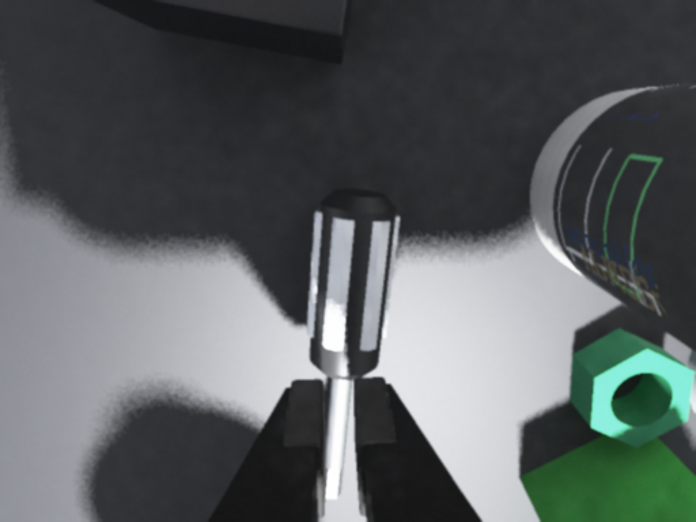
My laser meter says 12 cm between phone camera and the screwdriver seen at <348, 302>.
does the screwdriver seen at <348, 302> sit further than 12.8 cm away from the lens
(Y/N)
N.
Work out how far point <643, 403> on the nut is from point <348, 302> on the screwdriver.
9.4 cm.
